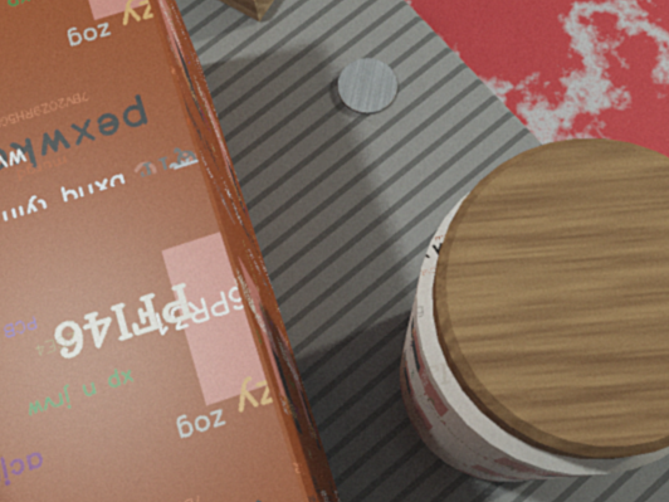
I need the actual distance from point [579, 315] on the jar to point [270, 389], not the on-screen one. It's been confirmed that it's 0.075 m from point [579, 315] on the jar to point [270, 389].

0.075 m

